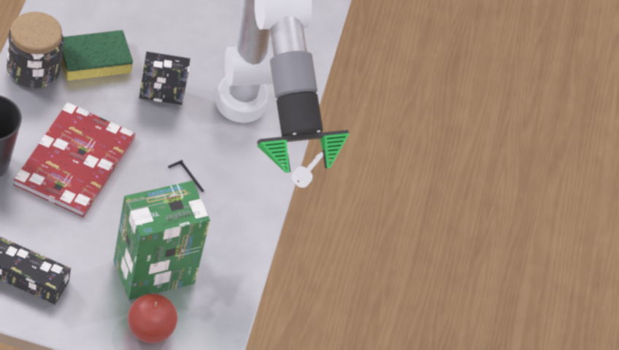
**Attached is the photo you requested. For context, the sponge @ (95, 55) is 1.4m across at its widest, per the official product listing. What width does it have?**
It looks closer to 0.07m, so I'd double-check that 1.4m.

